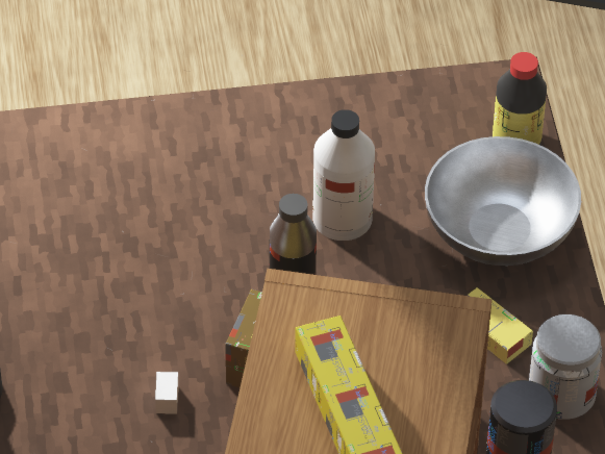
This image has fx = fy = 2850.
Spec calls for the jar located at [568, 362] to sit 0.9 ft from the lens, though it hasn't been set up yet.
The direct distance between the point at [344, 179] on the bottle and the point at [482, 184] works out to 0.6 ft.
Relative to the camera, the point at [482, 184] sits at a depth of 10.4 ft.
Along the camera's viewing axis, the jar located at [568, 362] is 9.6 ft out.
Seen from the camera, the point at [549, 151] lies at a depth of 10.3 ft.
